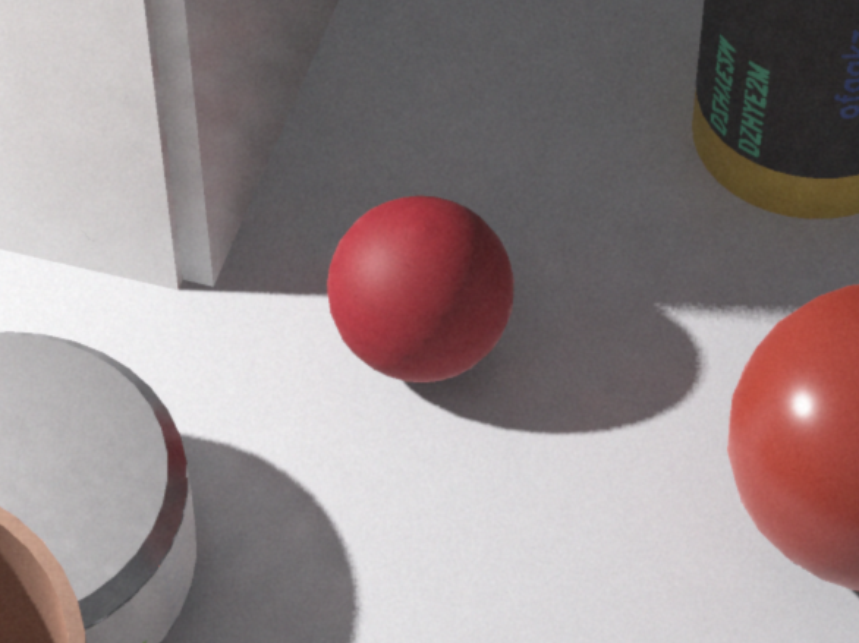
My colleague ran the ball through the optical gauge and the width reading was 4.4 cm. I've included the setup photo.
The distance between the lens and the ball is 66.1 cm.
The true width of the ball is 4.4 cm.
